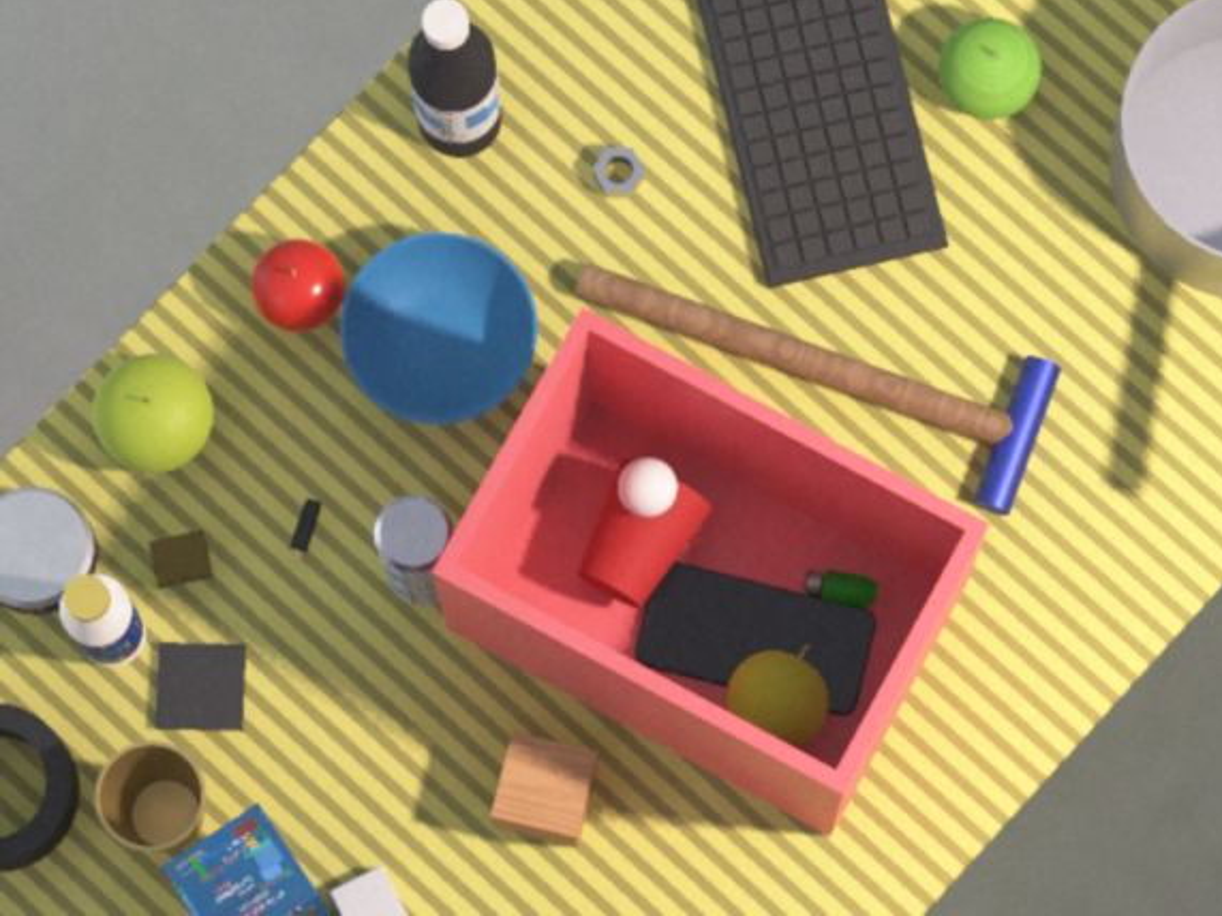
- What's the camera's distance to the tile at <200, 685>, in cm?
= 313
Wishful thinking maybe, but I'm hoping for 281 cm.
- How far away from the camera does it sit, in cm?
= 313
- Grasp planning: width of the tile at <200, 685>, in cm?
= 6
